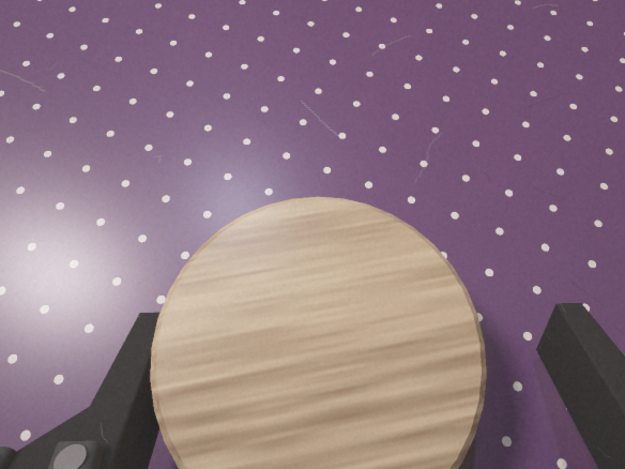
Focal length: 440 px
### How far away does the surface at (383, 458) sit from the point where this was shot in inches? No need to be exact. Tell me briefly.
3 inches or so.

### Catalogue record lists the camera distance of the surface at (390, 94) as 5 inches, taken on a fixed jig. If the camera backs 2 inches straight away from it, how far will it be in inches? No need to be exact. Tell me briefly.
That would be 7 inches.

